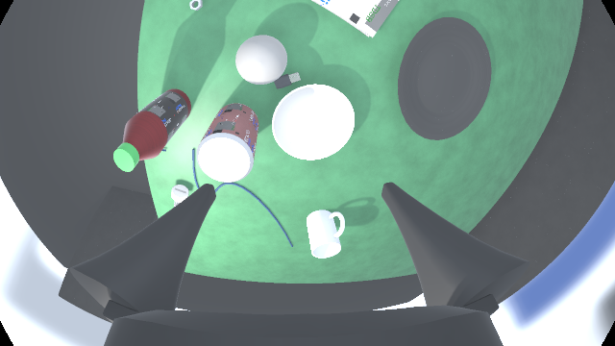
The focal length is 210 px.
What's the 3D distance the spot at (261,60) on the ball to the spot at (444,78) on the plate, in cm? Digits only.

32.6

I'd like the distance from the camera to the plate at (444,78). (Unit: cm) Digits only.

31.1

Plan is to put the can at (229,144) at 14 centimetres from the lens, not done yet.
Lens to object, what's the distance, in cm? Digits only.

23.2

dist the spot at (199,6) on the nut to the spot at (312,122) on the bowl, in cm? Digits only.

25.7

